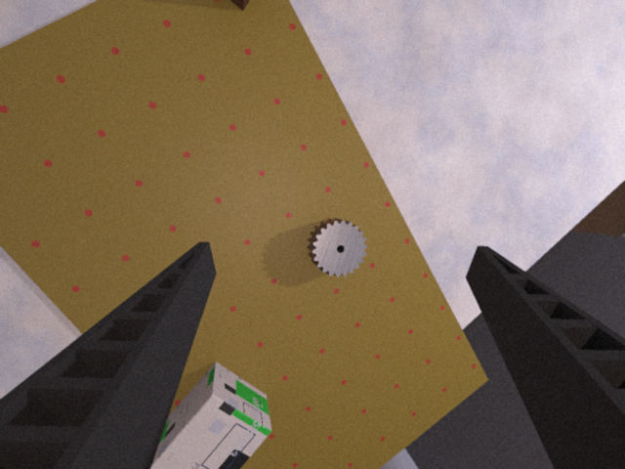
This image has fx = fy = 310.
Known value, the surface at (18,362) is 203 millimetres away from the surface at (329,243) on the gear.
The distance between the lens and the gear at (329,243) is 206 millimetres.
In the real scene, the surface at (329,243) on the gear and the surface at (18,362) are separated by 203 millimetres, point to point.
